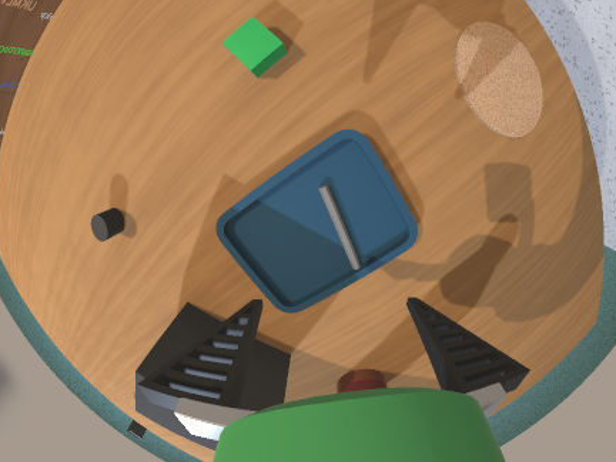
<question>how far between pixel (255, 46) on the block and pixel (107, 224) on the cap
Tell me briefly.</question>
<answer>That's roughly 183 millimeters.</answer>
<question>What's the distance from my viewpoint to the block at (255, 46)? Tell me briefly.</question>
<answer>It's about 121 millimeters away.</answer>
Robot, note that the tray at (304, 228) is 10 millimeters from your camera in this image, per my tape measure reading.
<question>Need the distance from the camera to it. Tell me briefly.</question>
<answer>I think there's been a mix-up: it looks like 176 millimeters, not 10 millimeters.</answer>
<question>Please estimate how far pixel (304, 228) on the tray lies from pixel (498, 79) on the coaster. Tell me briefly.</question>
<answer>The distance is about 200 millimeters.</answer>
